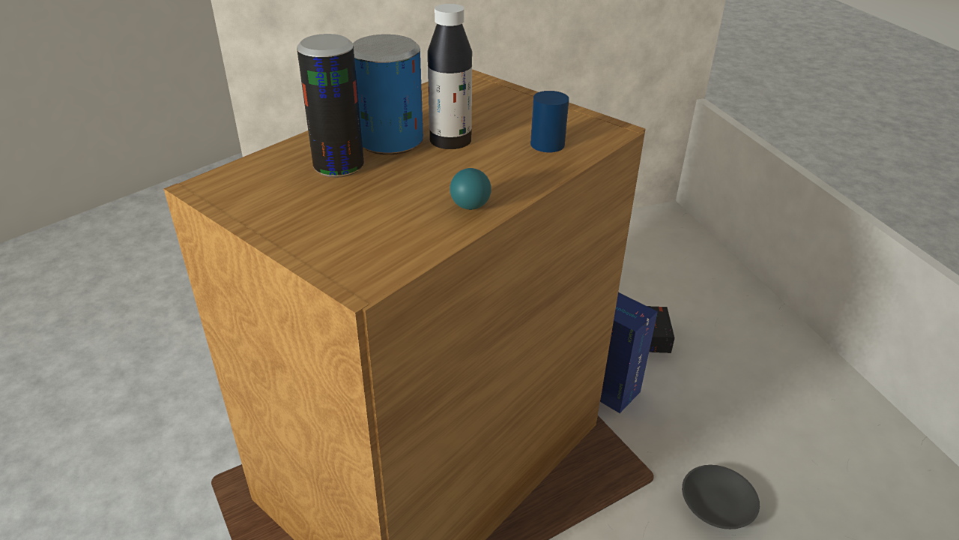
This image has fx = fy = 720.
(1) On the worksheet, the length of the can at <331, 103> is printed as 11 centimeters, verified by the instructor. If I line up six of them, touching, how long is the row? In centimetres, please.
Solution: 66 centimeters
